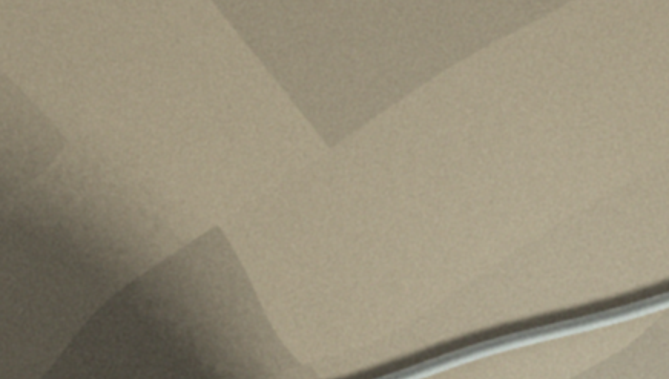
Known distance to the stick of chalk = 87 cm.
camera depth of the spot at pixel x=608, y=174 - 18.9 cm
